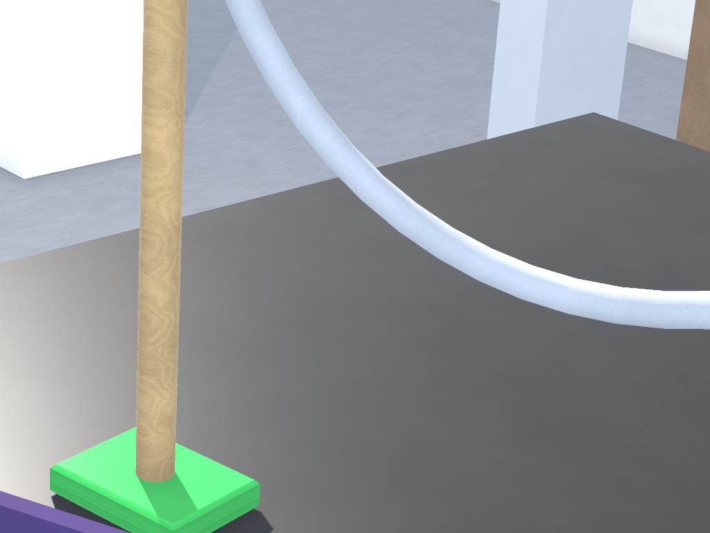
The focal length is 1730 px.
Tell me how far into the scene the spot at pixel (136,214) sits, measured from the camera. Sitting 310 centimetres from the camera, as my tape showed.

I'll go with the given 310 centimetres.

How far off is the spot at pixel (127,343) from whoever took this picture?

97.3 centimetres from the camera.

